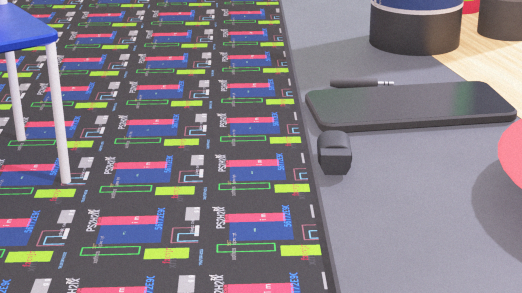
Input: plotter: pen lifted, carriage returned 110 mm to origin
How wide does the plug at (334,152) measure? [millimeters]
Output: 23
